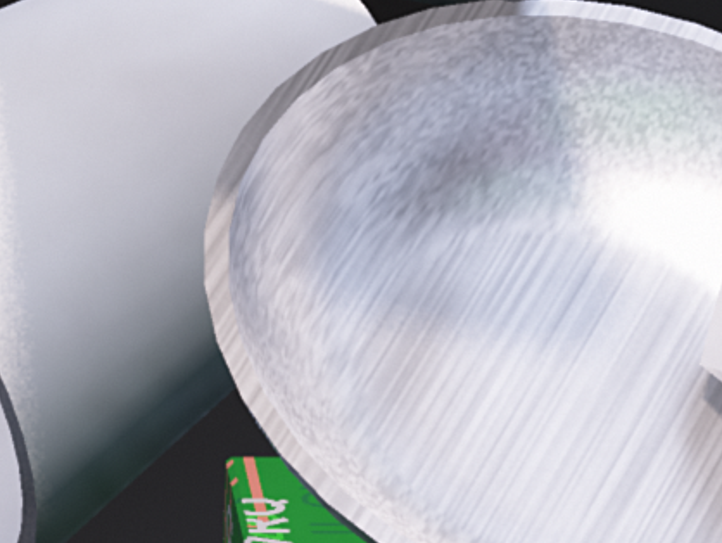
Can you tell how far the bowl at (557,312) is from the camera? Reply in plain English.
It's about 838 mm away.
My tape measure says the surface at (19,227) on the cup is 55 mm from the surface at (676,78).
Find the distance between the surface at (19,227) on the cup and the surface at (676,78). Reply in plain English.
55 mm
